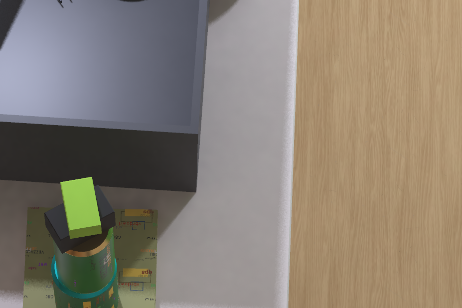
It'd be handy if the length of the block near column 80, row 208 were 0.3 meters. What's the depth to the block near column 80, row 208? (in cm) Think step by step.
Physical size ≈ 6.1 cm
Endpoints: (75, 179), (86, 235)
Size in pixels = sqrt((86 - 75)^2 + (235 - 179)^2) = 57 px
Focal length ≈ 2330 px
Distance from the camera = focal length * physical size / size in pixels = 2330 * 6.1 / 57 = 249.4 cm
